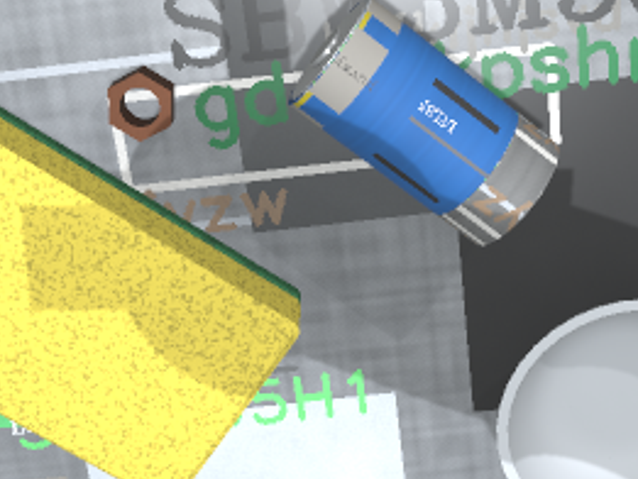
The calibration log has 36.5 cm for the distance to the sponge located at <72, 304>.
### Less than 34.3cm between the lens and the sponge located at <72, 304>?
no

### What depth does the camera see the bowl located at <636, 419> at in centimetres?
41cm from the camera.

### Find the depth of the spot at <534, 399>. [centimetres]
40.2cm from the camera.

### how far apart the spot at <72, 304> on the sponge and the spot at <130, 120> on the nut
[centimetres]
6.1cm

